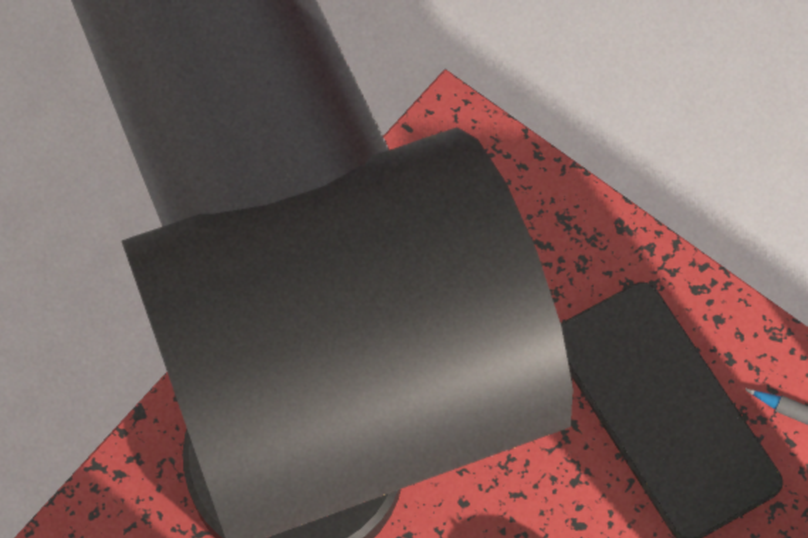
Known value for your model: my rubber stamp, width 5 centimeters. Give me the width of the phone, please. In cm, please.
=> Approximately 8 centimeters
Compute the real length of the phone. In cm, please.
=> Approximately 16 centimeters
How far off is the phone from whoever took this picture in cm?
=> Approximately 98 centimeters
